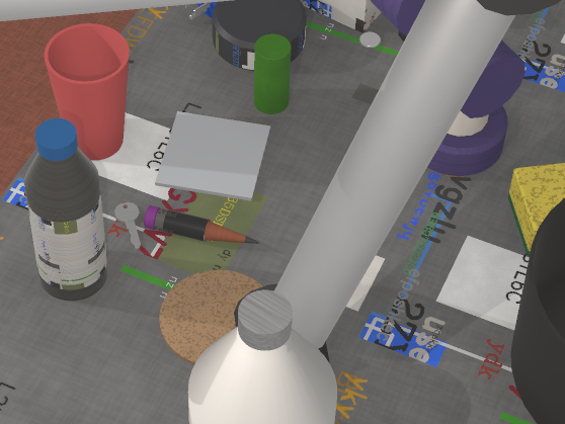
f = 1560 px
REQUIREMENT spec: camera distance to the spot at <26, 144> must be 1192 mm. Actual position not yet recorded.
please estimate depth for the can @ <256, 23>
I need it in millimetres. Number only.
1396
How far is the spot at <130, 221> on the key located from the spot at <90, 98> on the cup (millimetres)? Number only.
107
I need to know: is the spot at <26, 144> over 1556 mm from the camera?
Yep
